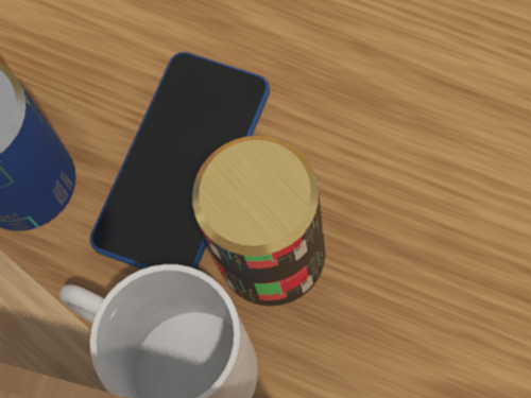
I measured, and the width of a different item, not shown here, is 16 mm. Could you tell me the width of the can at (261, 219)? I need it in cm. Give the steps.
Distance from the camera ≈ 57.4 cm
Edge pixels: (209, 245), (318, 195)
Apparent size = √((318 − 209)² + (245 − 195)²) = 120 px
Focal length ≈ 1110 px
Real size = distance from the camera × apparent size / focal length = 57.4 × 120 / 1110 = 6.2 cm
